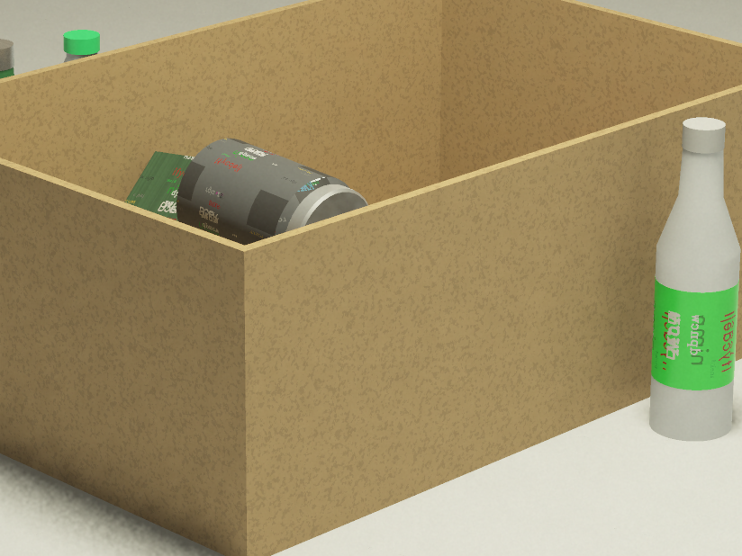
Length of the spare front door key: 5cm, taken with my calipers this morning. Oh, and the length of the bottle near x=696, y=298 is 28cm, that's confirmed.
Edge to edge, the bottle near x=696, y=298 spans 7cm.
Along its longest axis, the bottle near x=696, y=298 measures 28cm.
